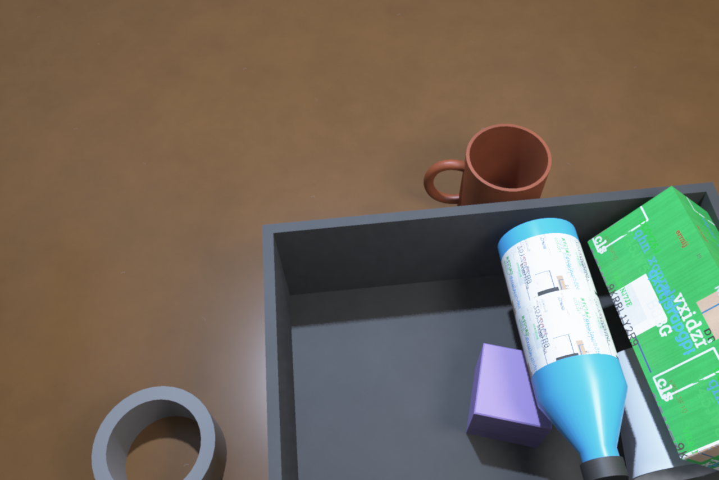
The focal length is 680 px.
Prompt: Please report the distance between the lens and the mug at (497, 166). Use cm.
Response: 69.2 centimeters

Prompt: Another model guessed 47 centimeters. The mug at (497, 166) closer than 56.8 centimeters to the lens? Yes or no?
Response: No

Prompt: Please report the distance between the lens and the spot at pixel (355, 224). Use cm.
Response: 56 centimeters

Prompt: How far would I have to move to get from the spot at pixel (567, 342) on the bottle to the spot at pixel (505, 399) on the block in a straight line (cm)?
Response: 7.8 centimeters

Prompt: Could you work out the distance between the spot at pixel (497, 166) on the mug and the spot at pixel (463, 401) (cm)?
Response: 24.1 centimeters

